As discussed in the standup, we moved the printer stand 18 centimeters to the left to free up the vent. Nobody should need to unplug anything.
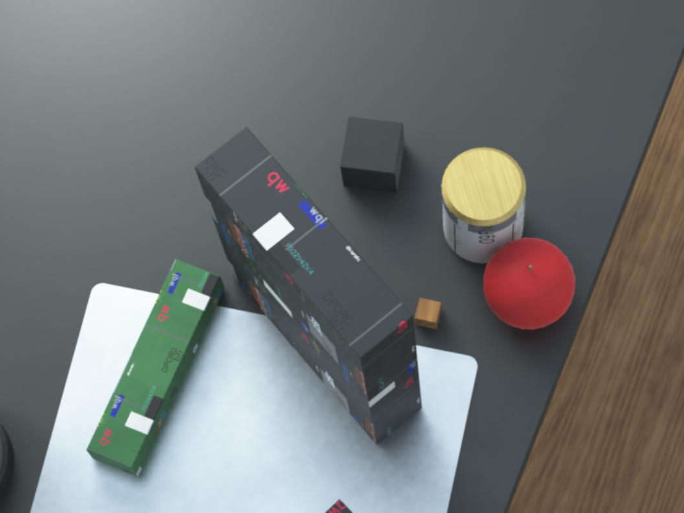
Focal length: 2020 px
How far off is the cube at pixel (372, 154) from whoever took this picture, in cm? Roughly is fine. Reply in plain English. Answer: Close to 186 centimeters.
